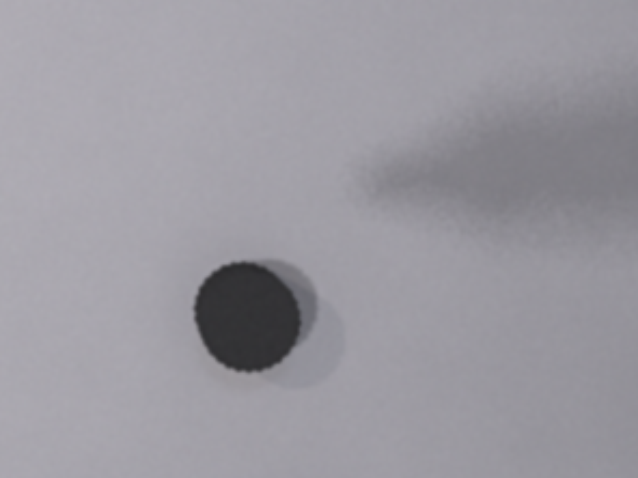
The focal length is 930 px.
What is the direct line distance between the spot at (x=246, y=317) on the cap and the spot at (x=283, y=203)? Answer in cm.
5.9 cm
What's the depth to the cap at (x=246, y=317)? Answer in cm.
40.7 cm
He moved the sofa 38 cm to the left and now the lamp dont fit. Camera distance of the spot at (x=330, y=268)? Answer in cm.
44.3 cm
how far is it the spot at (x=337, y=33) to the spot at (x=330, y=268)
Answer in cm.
10.9 cm
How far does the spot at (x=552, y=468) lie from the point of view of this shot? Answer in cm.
48.4 cm
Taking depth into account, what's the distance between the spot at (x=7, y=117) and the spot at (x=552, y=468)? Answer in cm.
31.5 cm
